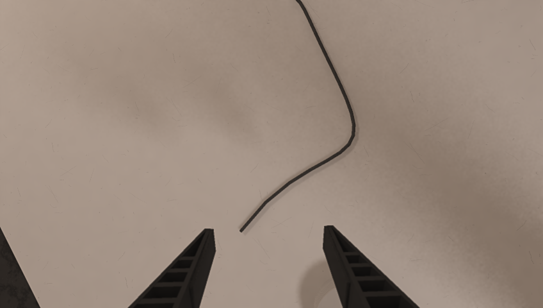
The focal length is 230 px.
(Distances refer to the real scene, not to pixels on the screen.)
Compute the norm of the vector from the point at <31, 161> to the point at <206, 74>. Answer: Roughly 227 millimetres
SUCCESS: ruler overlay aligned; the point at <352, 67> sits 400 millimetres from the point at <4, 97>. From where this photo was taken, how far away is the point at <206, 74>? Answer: Roughly 241 millimetres
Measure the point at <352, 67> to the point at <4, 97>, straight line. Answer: 400 millimetres
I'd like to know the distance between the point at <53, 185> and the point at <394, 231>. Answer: Roughly 369 millimetres
